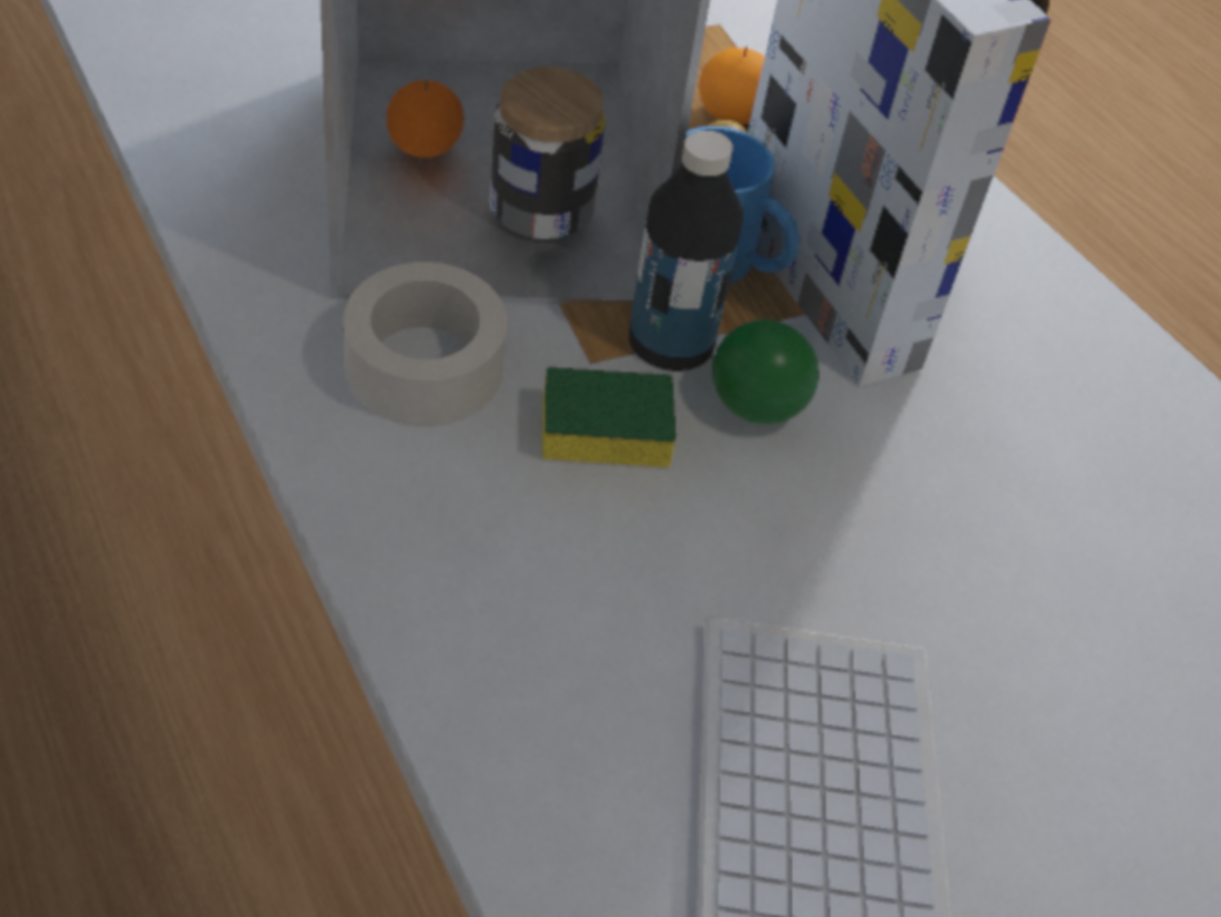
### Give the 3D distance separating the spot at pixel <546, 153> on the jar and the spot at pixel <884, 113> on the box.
245 mm

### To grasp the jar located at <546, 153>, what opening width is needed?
81 mm

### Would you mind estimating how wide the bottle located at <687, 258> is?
61 mm

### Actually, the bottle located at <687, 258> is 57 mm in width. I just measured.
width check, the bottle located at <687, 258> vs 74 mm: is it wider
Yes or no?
no

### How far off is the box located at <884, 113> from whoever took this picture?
890 mm

